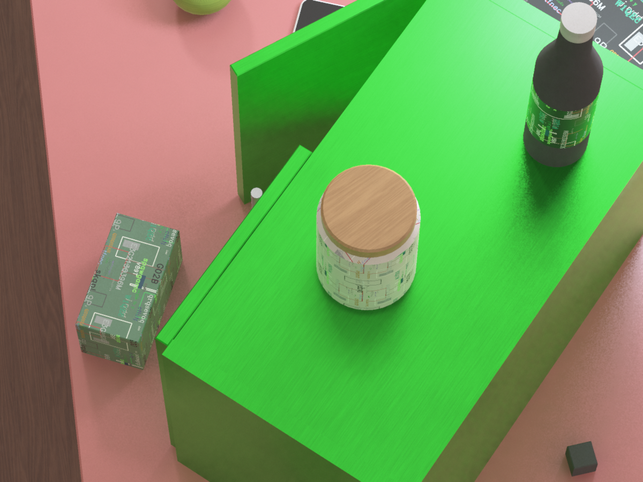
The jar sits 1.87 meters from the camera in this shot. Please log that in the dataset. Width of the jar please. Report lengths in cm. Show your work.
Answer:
Distance from the camera = 187.0 cm (your figure)
Edges: (316, 232), (418, 241)
Size in pixels = sqrt((418 - 316)^2 + (241 - 232)^2) = 102 px
Focal length: about 2630 px
Physical size = distance from the camera * size in pixels / focal length = 187.0 * 102 / 2630 = 7.3 cm
